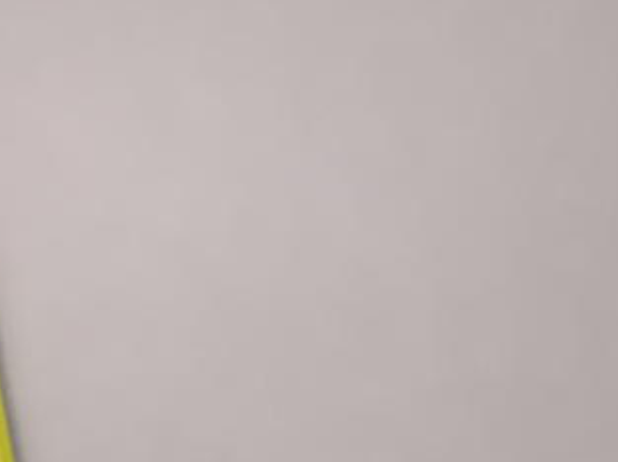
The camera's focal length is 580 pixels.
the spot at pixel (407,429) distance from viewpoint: 5.8 in.
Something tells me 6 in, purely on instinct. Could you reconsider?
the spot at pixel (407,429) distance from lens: 5.8 in.
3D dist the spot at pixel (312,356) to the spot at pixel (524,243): 2.4 in.
